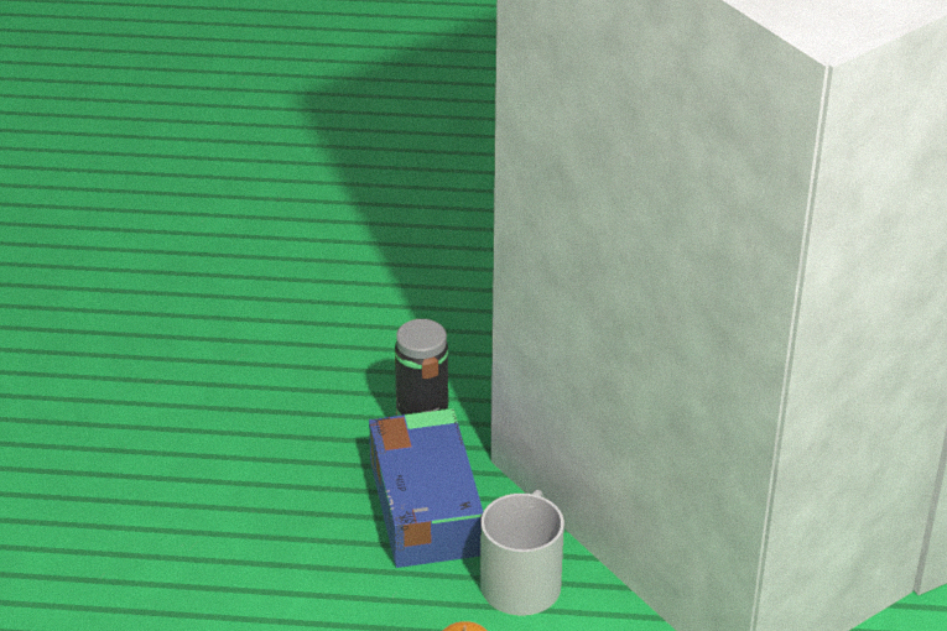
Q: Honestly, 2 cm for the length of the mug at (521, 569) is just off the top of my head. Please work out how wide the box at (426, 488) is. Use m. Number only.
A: 0.11
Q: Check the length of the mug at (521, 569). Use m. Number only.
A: 0.13
